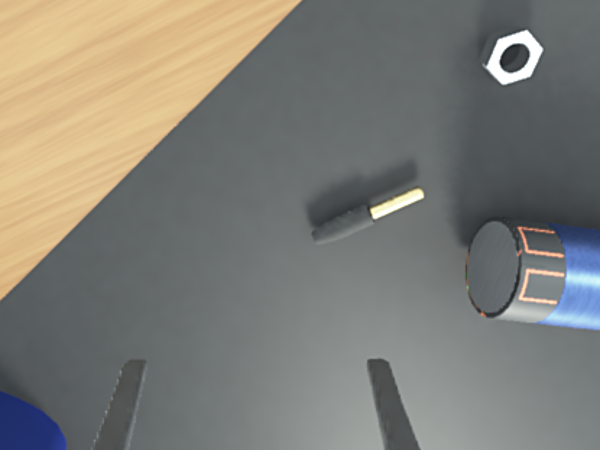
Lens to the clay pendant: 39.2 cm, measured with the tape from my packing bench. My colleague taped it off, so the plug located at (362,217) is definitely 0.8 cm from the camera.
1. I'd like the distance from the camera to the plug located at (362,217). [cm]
0.8 cm can't be right. It looks like about 16.8 cm.
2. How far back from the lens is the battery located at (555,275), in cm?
About 15.6 cm.
